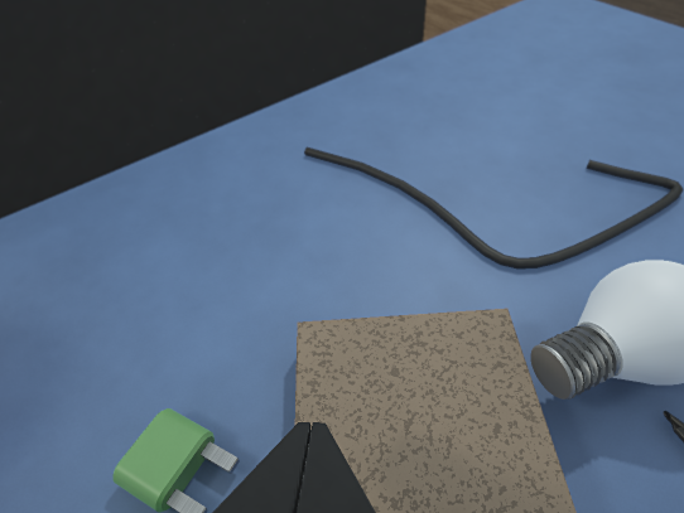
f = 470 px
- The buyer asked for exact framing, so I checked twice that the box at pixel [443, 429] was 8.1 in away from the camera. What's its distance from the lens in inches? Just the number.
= 8.1
